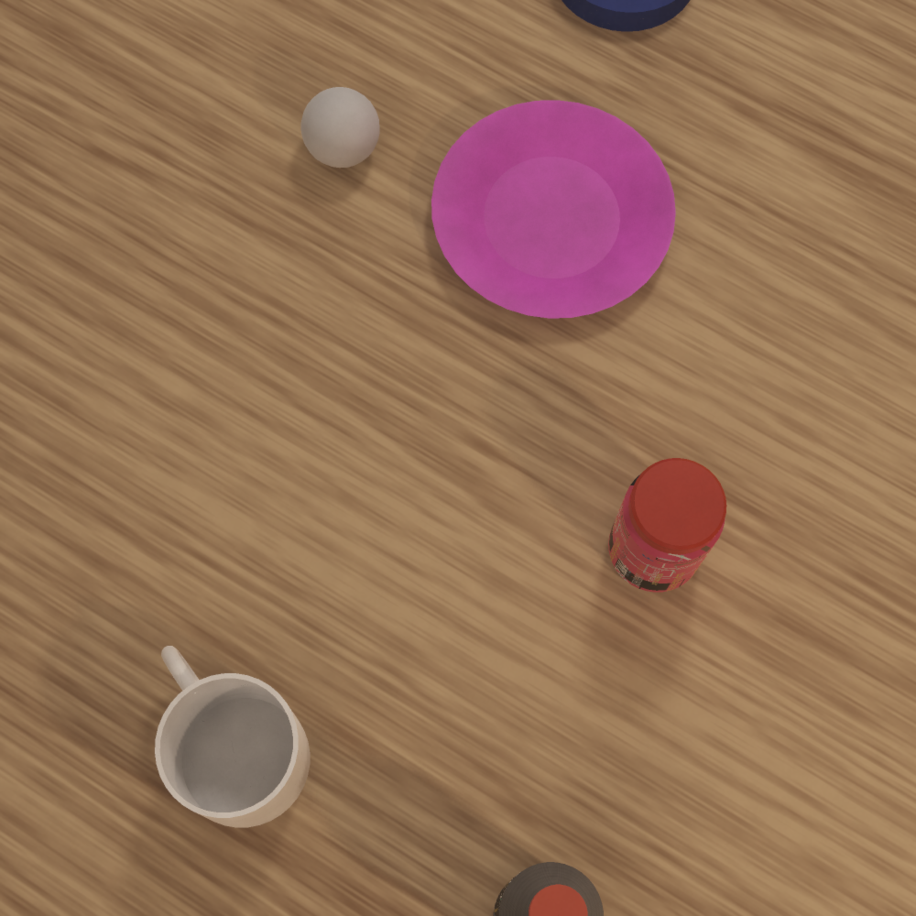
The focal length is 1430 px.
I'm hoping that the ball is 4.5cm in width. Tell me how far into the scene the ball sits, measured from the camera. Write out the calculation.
Real size ≈ 5.4 cm
Edge pixels: (301, 127), (378, 127)
Size in pixels = 378 - 301 = 77 px
Distance = focal length · real size / size in pixels = 1430 · 5.4 / 77 = 100.3 cm
